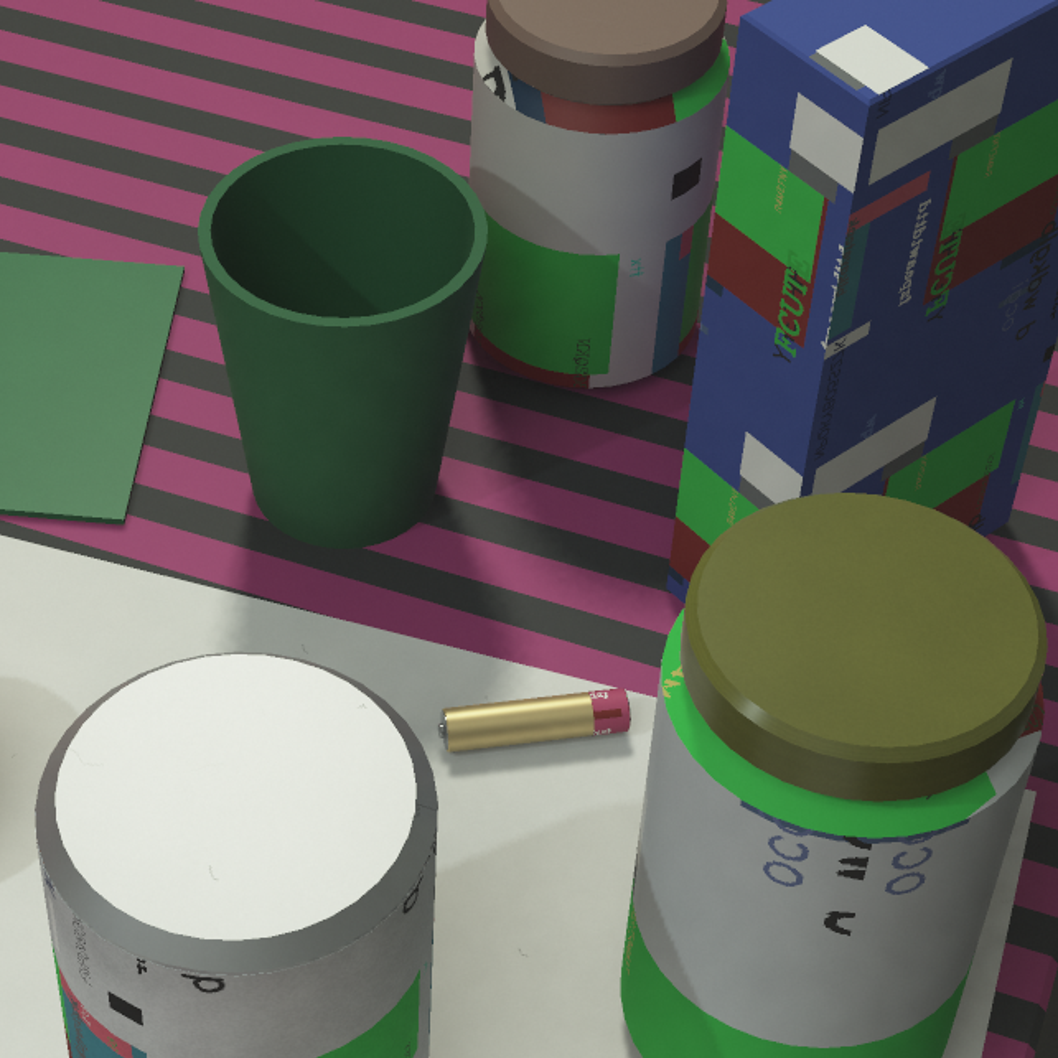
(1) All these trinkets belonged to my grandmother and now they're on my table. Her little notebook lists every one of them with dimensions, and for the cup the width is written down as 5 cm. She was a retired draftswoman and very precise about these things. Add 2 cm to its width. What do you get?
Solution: 7 cm
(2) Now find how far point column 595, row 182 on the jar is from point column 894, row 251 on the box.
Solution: 10 cm
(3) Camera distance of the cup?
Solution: 52 cm
